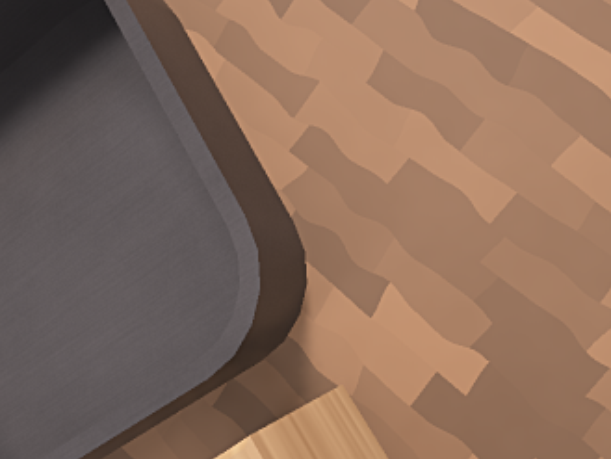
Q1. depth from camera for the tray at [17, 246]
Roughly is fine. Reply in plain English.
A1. About 21 centimetres from the camera.

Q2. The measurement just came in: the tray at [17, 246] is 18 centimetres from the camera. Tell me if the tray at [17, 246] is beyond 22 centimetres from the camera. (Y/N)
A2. N

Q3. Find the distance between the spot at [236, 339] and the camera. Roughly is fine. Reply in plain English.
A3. 13 centimetres.

